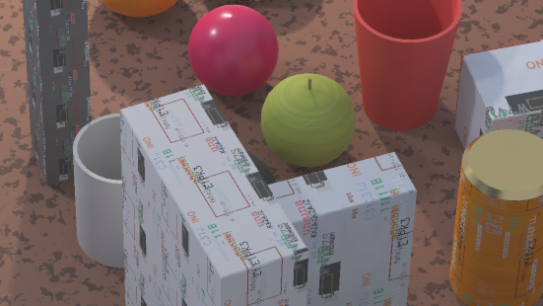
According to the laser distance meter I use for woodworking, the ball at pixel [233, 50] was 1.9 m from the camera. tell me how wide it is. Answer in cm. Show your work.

Distance from the camera ≈ 190.0 cm, as given
Edge pixels: (188, 50), (278, 50)
Size in pixels = 278 - 188 = 90 px
Focal length ≈ 2680 px
Real size = distance from the camera * size in pixels / focal length = 190.0 * 90 / 2680 = 6.4 cm
